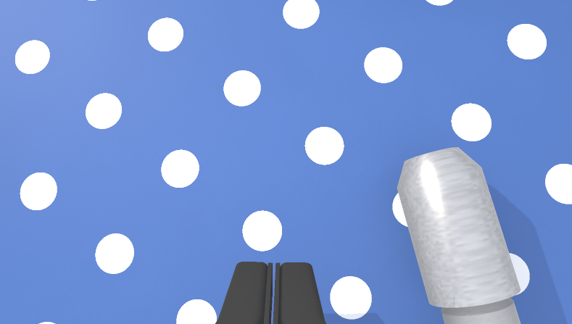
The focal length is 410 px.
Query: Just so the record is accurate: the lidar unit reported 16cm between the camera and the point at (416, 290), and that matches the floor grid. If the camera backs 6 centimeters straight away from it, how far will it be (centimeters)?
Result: 22 centimeters.
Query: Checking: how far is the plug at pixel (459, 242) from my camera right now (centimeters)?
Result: 13.4 centimeters.
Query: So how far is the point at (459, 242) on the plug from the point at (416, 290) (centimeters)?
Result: 3.6 centimeters.
